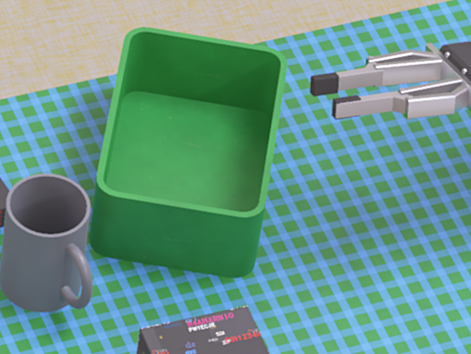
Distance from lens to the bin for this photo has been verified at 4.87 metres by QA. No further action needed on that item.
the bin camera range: 4.87 metres.
